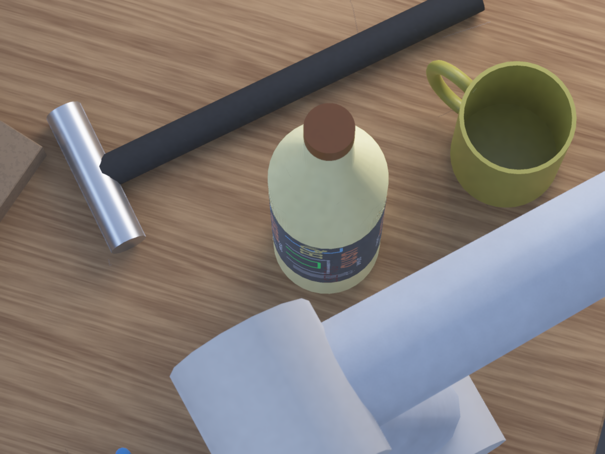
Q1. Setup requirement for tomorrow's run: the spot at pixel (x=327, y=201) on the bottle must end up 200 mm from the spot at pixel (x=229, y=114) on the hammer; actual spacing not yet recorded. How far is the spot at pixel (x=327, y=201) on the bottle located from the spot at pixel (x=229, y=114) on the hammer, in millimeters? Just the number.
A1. 234

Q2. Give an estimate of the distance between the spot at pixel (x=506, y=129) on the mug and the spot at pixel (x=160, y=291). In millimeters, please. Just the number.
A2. 275

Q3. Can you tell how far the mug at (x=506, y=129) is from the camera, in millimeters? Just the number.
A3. 1493

